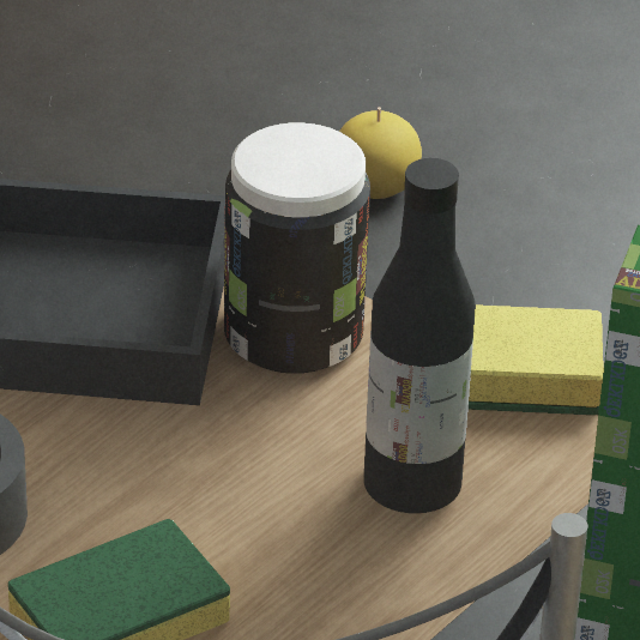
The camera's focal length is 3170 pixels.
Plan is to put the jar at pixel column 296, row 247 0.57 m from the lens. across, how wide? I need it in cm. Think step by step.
Distance from the camera ≈ 196.8 cm
Edges: (224, 246), (367, 249)
Apparent span = √((367 − 224)² + (249 − 246)²) = 143 px
True span = distance from the camera × apparent span ÷ focal length = 196.8 × 143 ÷ 3170 = 8.9 cm
